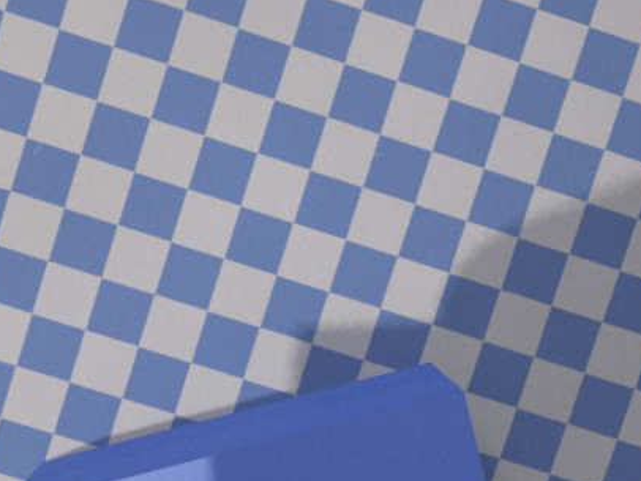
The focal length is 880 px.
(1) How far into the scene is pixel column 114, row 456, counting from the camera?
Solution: I'd say 203 millimeters.
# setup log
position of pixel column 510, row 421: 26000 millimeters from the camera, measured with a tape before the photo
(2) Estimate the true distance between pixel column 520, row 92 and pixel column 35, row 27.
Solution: Close to 120 millimeters.
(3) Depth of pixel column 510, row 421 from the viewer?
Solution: 26000 millimeters can't be right. It looks like about 224 millimeters.
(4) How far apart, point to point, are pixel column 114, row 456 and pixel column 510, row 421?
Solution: roughly 99 millimeters
